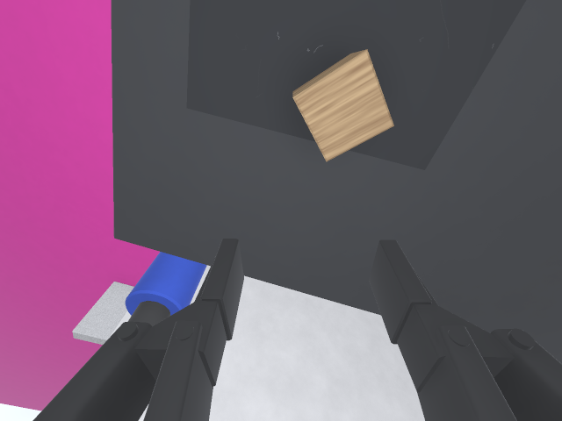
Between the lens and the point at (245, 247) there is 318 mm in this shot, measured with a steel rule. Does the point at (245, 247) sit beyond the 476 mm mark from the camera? no
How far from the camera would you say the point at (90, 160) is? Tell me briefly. The z-distance from the camera to the point at (90, 160) is 1205 mm.
